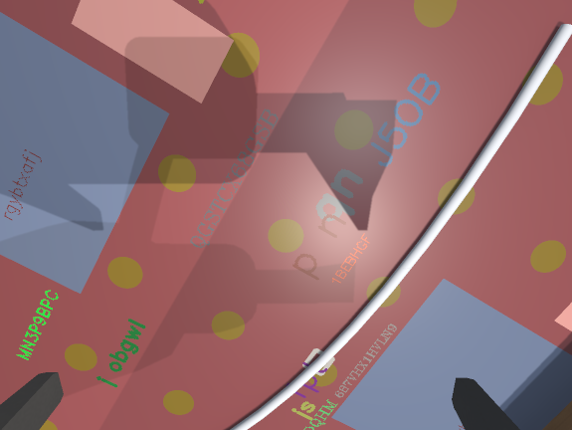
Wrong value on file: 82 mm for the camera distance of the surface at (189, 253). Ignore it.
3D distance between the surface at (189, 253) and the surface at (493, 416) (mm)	133
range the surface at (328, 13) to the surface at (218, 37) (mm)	46
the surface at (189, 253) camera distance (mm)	166
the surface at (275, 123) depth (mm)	148
